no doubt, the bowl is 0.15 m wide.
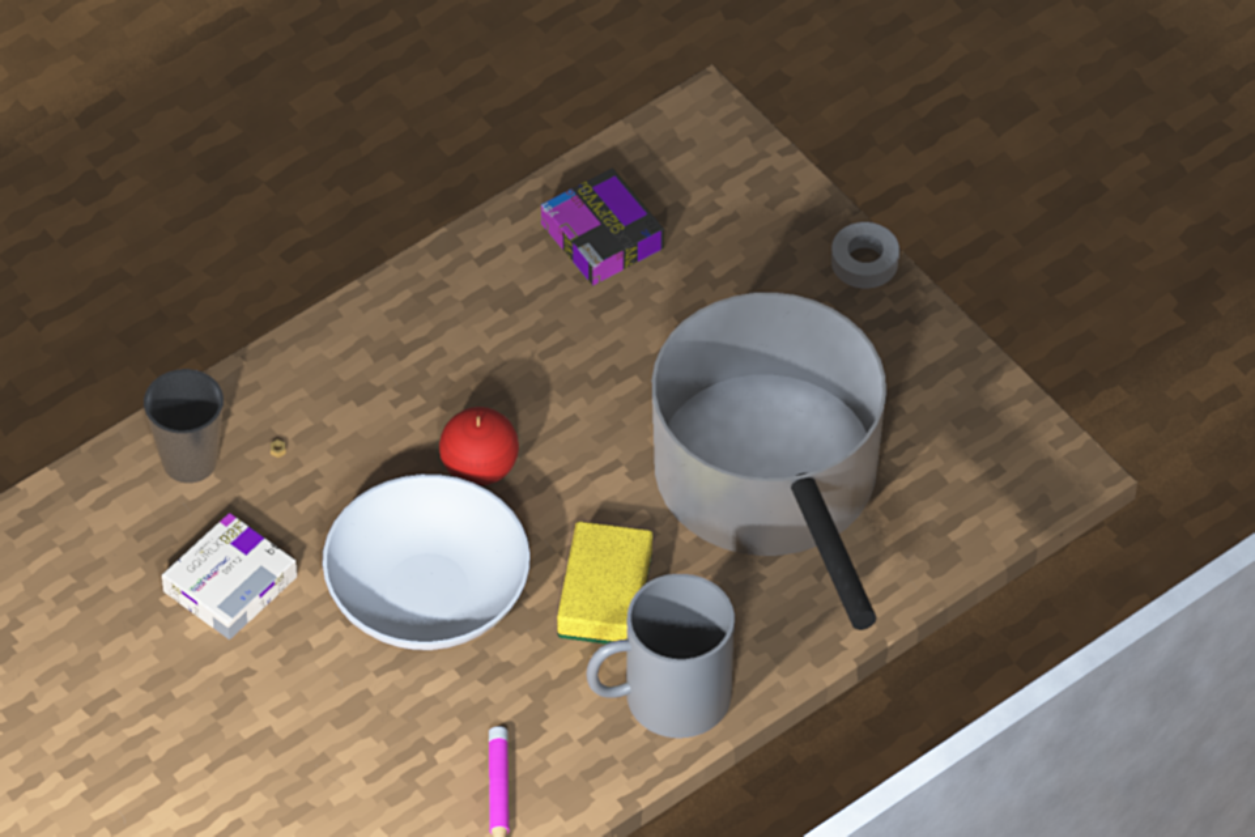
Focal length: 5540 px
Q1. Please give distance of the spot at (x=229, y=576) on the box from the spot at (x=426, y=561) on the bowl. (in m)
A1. Straight line: 0.15 m.

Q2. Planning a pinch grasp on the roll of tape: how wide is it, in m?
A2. 0.05 m

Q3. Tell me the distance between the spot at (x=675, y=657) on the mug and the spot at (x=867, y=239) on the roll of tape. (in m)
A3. It comes to 0.41 m.

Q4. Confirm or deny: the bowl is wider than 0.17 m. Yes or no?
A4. No.

